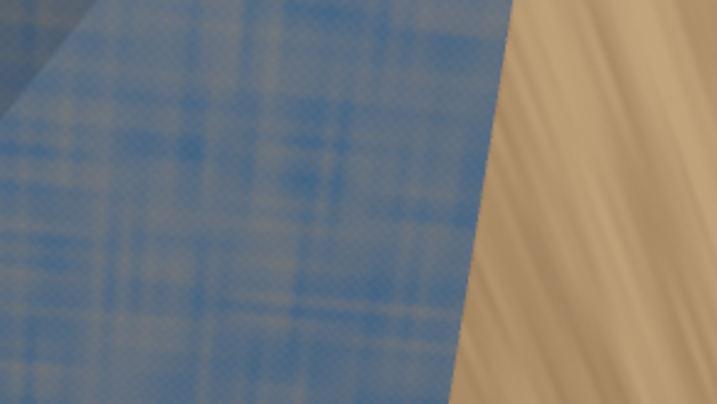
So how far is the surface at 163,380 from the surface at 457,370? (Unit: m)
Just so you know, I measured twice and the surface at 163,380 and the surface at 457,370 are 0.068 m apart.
0.068
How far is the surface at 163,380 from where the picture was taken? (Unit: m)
0.27
